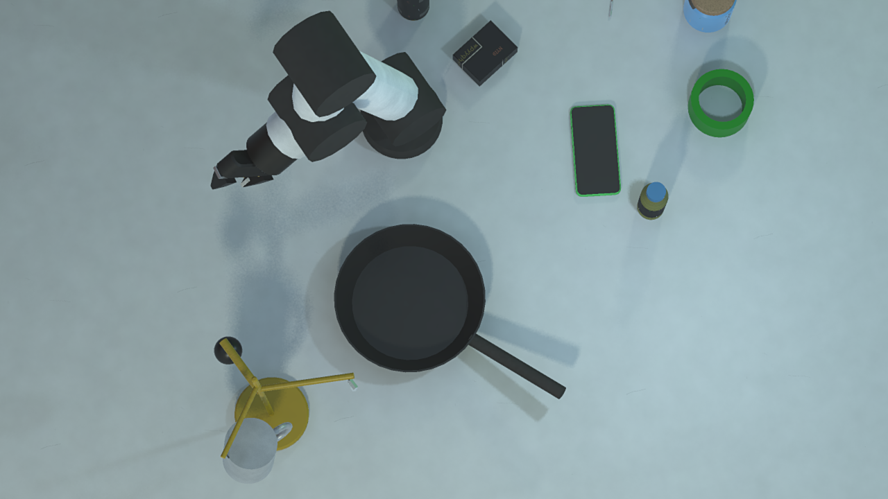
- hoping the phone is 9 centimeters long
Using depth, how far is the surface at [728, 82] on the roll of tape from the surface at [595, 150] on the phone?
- 24 centimeters
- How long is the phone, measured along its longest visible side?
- 15 centimeters
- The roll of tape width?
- 10 centimeters
